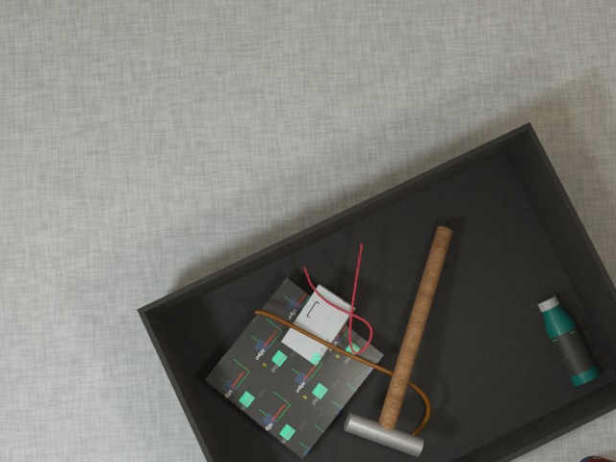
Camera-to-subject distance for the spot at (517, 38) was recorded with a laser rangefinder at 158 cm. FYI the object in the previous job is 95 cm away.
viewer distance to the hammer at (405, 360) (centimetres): 143
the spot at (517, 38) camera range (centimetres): 158
